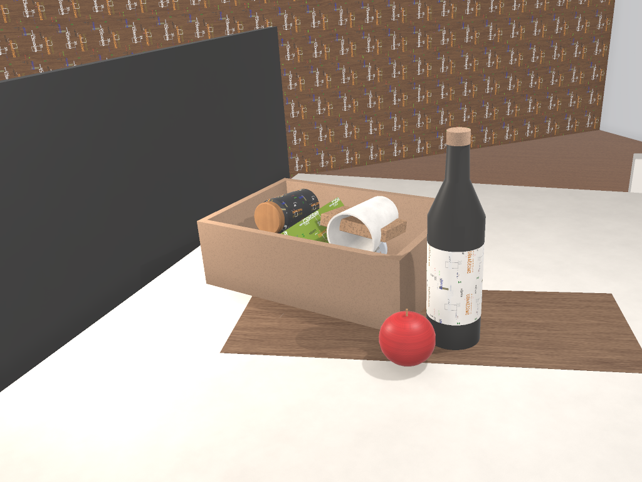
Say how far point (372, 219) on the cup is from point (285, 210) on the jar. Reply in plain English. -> From point (372, 219) on the cup to point (285, 210) on the jar it is 18 cm.
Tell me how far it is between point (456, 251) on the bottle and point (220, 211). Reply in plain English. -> Straight-line distance, point (456, 251) on the bottle to point (220, 211): 46.1 cm.
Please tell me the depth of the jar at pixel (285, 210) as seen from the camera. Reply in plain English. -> The jar at pixel (285, 210) is at a depth of 106 cm.
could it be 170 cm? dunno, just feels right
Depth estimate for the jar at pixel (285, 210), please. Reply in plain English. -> Relative to the camera, the jar at pixel (285, 210) sits at a depth of 106 cm.
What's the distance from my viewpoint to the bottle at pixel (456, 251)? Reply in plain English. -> The distance between the lens and the bottle at pixel (456, 251) is 78.5 cm.
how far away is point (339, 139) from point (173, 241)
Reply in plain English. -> Straight-line distance, point (173, 241) to point (339, 139): 299.4 cm.
